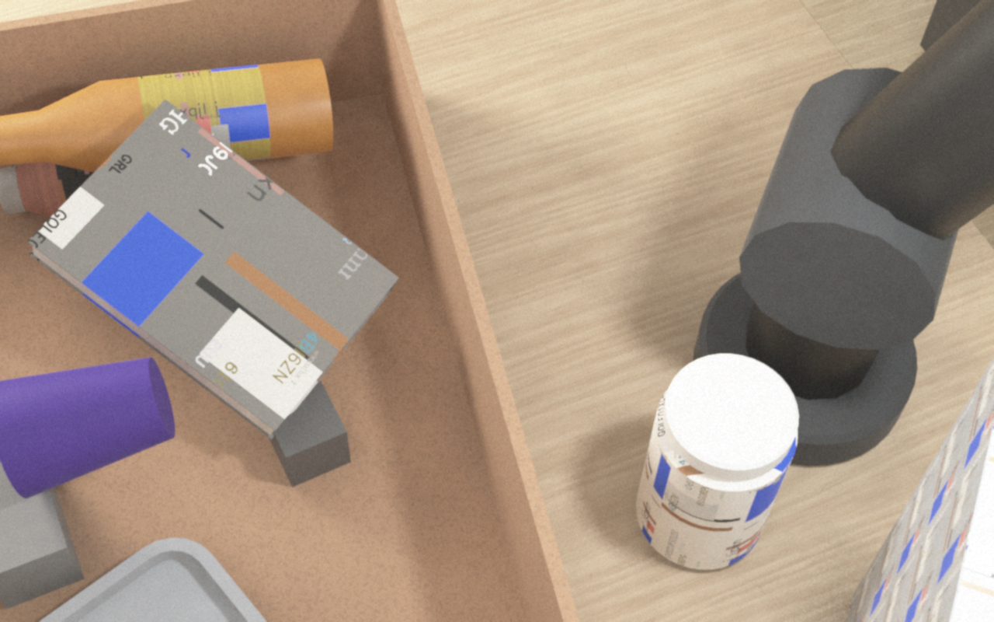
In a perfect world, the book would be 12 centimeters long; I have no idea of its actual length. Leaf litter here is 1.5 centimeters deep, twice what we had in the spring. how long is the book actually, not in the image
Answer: 18 centimeters
